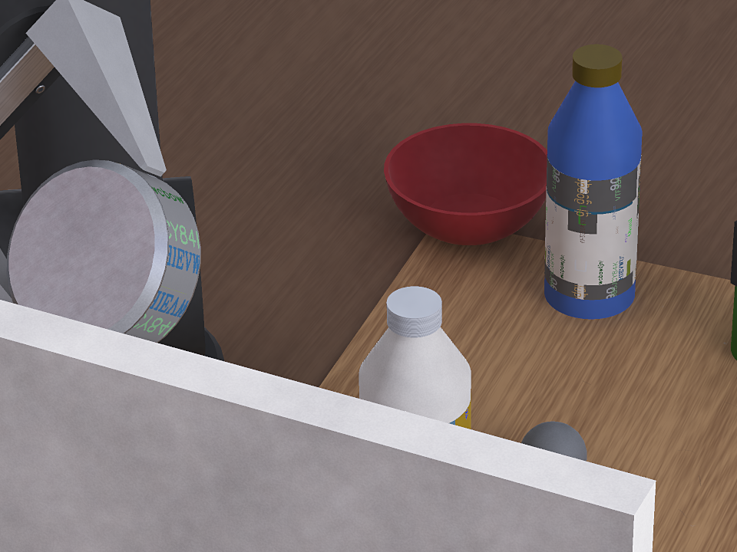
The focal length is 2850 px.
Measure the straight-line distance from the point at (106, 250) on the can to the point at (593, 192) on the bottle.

56.6cm.

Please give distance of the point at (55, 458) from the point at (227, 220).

86.8cm.

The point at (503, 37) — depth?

210cm.

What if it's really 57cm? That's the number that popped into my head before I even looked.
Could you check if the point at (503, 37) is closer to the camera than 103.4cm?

No.

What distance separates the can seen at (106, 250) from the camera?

124cm.

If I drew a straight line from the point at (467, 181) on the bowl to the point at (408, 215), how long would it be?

8.2cm.

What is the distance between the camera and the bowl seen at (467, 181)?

191.6cm.

